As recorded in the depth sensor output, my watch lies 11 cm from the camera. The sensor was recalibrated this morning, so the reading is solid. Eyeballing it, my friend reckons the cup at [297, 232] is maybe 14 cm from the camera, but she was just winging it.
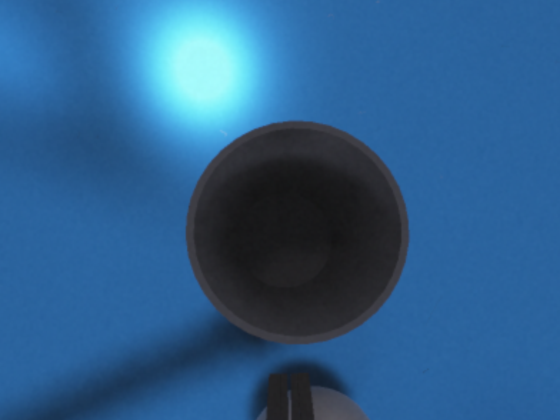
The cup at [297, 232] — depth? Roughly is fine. 27 cm
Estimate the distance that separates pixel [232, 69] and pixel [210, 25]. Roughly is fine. 3 cm
